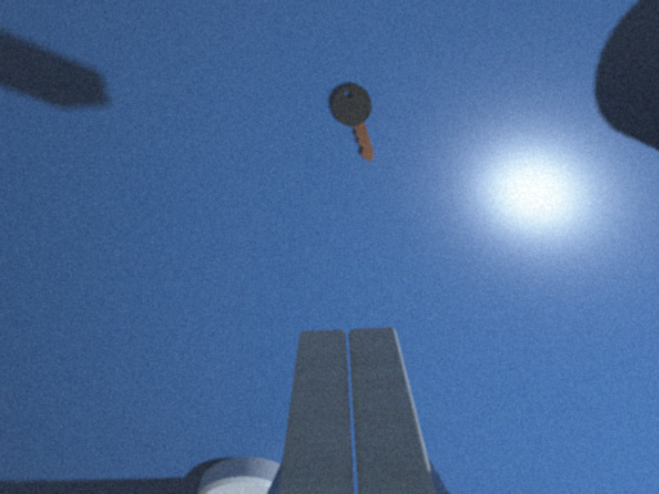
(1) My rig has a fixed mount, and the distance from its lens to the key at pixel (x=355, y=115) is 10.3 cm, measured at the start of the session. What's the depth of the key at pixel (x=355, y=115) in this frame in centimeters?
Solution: 10.3 cm.
